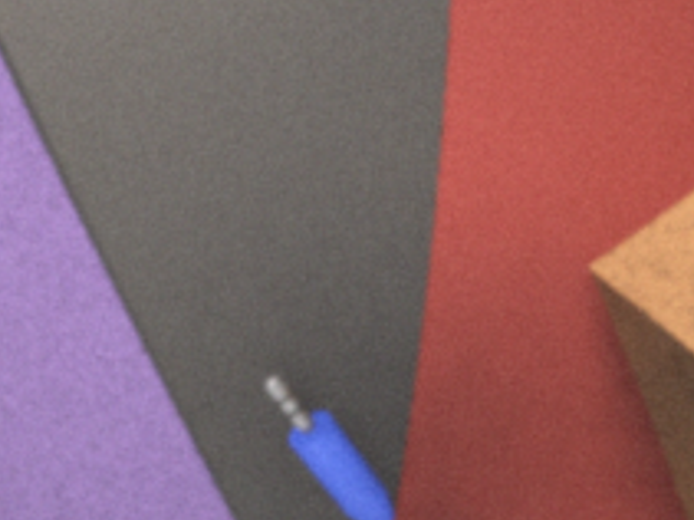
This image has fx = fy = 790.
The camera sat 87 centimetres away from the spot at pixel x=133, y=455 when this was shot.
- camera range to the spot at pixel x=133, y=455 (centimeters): 87
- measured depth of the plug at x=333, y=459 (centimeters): 12.6
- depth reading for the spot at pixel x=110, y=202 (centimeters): 11.3
